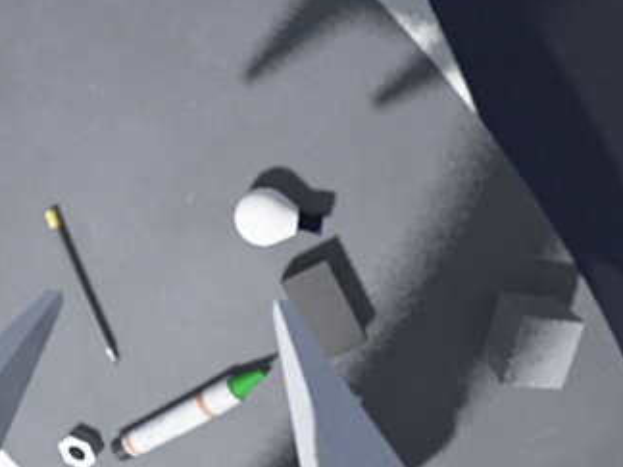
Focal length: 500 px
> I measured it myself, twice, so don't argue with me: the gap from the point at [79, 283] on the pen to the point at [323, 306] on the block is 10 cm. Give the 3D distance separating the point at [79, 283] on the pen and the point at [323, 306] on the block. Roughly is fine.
Straight line: 10 cm.
